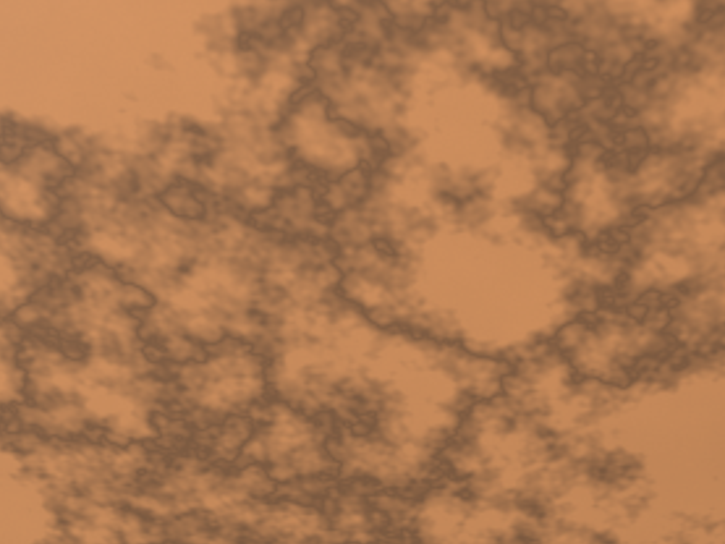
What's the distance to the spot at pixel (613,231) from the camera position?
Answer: 267 mm.
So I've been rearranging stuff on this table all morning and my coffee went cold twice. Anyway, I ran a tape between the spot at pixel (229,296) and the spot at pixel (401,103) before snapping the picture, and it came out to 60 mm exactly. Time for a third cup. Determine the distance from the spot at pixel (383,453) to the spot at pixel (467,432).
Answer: 20 mm.
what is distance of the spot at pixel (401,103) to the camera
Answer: 250 mm.
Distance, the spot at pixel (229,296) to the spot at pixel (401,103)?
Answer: 60 mm.
